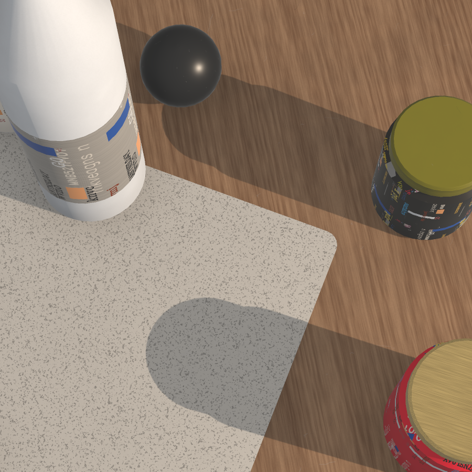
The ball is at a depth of 84 centimetres.
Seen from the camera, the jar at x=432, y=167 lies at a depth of 76 centimetres.
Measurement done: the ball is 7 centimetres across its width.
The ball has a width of 7 centimetres.
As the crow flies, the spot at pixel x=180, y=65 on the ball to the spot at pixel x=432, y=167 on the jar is 23 centimetres.
